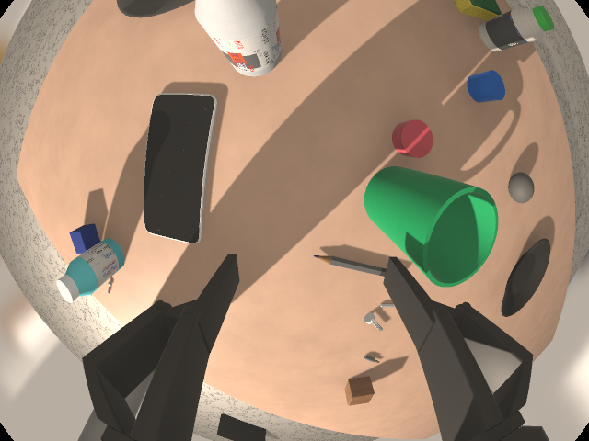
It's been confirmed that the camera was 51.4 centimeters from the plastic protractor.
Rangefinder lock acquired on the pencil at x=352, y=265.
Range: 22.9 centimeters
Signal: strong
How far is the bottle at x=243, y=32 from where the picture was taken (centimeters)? approximately 9.4 centimeters
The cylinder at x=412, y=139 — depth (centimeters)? approximately 17.7 centimeters
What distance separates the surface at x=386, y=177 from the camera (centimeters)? approximately 18.3 centimeters
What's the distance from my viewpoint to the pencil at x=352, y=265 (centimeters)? 22.9 centimeters
